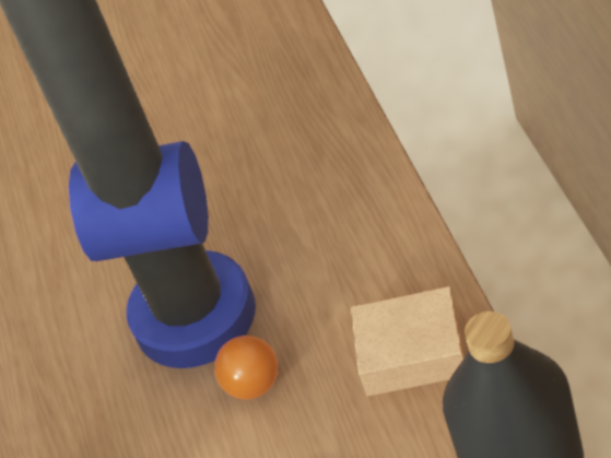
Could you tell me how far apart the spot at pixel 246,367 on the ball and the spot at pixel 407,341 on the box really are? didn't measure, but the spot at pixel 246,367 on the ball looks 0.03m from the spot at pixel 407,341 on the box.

0.14m

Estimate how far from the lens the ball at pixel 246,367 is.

1.42m

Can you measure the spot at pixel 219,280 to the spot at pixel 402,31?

1.57m

